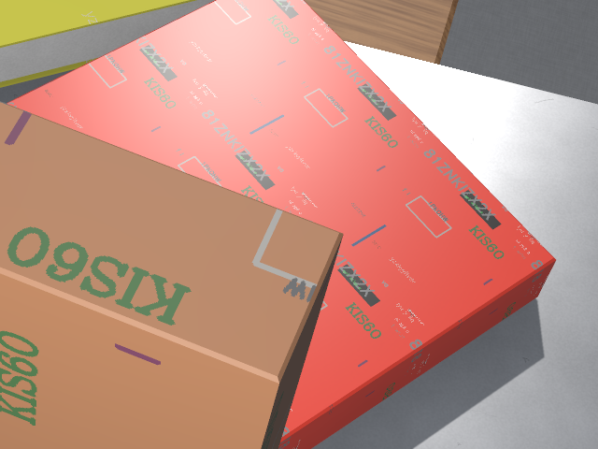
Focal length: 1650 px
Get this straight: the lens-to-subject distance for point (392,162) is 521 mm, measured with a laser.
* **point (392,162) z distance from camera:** 521 mm
